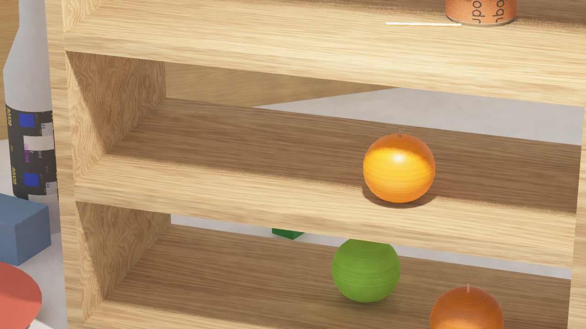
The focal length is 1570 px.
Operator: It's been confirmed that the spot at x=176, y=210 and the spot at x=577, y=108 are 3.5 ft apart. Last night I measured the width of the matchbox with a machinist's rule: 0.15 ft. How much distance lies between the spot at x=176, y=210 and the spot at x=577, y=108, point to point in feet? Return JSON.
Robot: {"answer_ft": 3.5}
